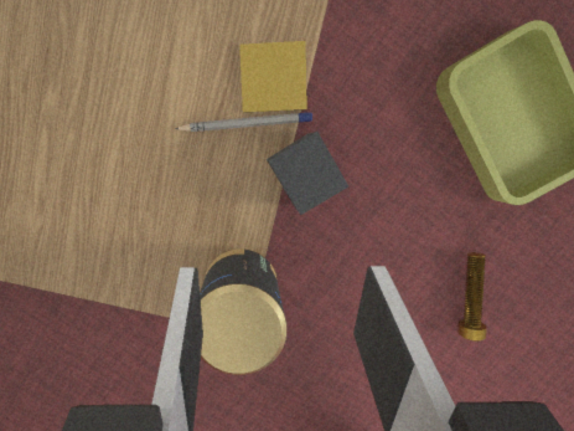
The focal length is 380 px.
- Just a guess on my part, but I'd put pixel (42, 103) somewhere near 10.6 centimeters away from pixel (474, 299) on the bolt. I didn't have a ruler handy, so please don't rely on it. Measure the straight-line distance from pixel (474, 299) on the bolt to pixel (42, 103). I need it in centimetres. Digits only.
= 46.1
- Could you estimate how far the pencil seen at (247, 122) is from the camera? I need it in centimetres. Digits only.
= 35.7
